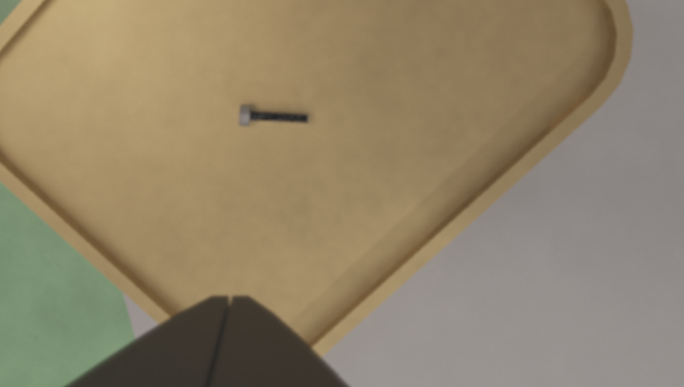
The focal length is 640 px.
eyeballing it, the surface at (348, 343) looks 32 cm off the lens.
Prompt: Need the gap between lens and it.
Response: 36.4 cm

